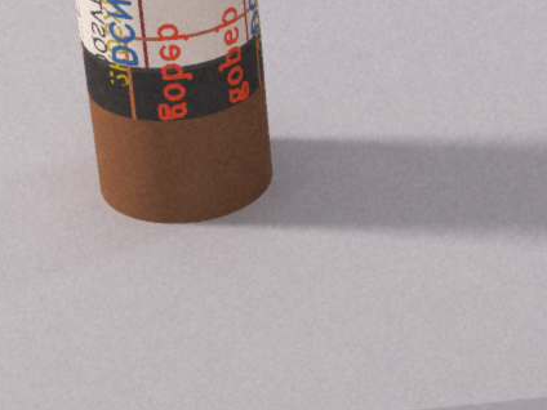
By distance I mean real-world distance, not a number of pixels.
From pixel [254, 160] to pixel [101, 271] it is 0.067 m.
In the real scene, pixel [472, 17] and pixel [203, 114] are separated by 0.175 m, point to point.
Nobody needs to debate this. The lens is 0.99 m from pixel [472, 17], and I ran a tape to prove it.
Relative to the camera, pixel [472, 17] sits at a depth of 0.99 m.
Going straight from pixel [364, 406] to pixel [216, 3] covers 0.149 m.
